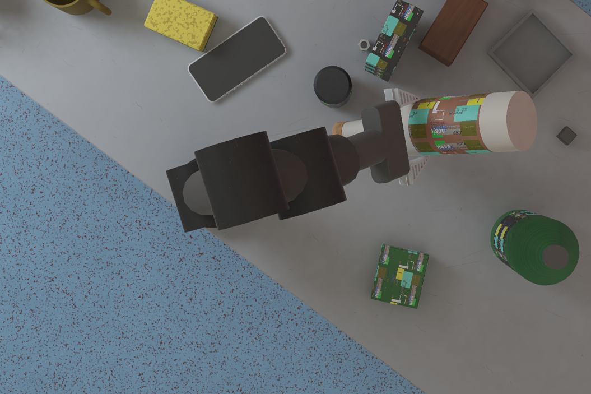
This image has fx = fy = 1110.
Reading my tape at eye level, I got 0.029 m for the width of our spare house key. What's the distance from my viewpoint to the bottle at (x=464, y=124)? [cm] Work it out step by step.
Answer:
Actual size ≈ 7.5 cm
Endpoints: (467, 94), (471, 153)
Size in pixels = √((471 - 467)² + (153 - 94)²) = 59 px
Depth = focal length · actual size / size in pixels = 1110 · 7.5 / 59 = 141.1 cm
